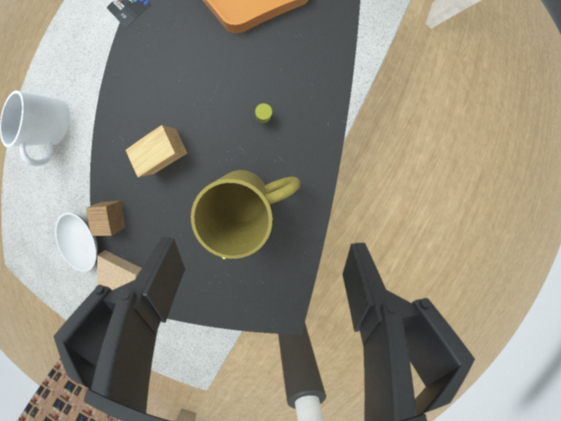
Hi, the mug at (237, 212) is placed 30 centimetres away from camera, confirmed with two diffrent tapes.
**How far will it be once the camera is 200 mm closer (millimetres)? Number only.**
100

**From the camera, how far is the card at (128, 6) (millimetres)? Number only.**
209

